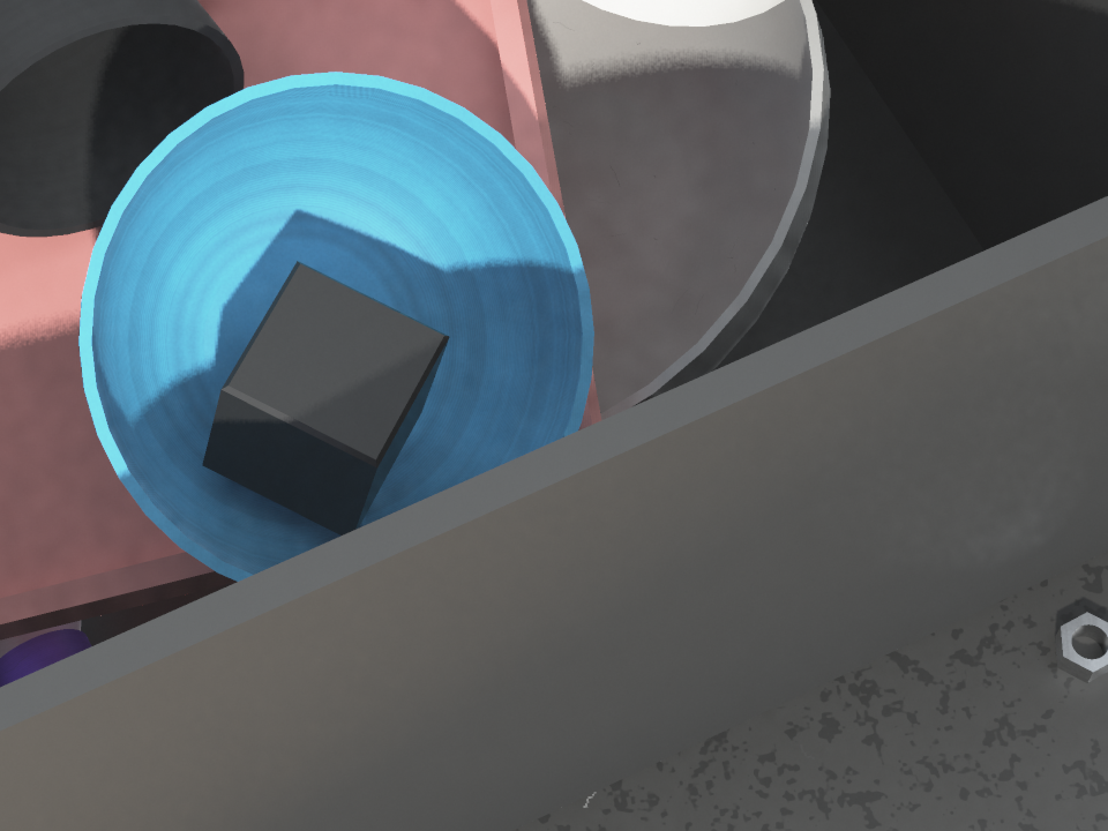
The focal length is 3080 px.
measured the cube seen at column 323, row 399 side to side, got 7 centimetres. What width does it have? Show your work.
Actual span = 7.0 cm (from the question)
No estimate is needed, so the answer is 7.0 cm.
